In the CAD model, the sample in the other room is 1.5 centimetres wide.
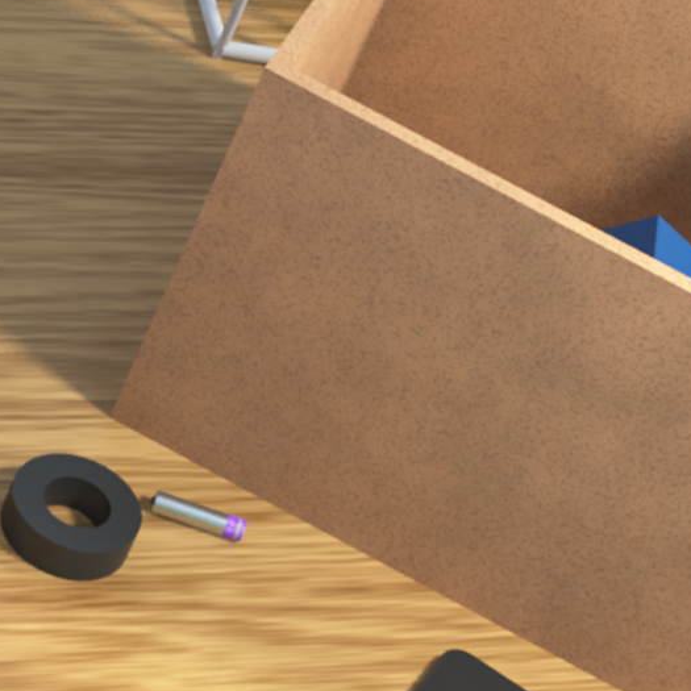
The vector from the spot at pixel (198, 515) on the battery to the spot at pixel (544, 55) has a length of 35 centimetres.
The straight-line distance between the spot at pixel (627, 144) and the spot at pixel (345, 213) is 32 centimetres.
